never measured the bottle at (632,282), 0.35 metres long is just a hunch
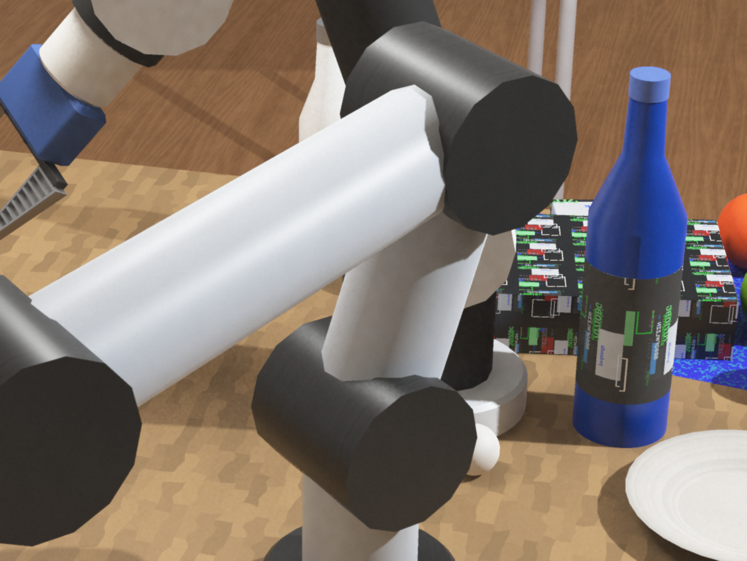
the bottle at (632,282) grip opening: 0.07 metres
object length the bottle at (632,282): 0.31 metres
